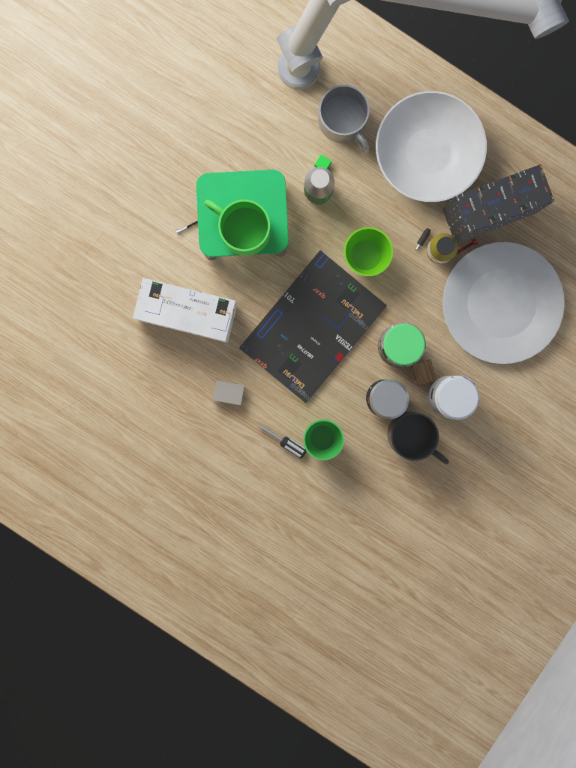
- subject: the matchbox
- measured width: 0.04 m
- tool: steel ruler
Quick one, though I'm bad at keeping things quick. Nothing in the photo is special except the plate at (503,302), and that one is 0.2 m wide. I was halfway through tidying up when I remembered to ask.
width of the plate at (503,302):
0.2 m
